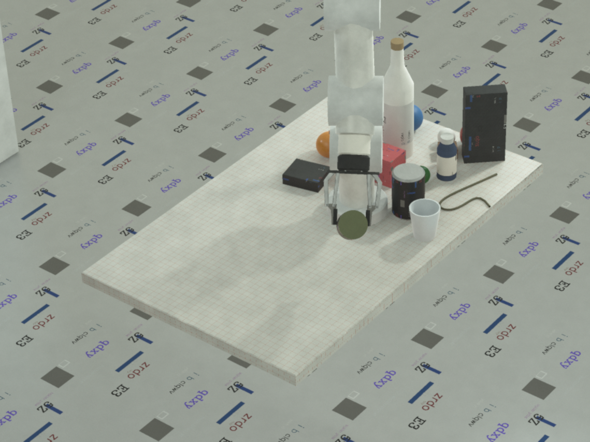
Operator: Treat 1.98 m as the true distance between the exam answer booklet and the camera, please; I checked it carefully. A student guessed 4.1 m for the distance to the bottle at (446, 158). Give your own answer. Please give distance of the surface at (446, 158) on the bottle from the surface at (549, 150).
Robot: 1.5 m.
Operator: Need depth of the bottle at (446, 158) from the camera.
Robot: 4.25 m.
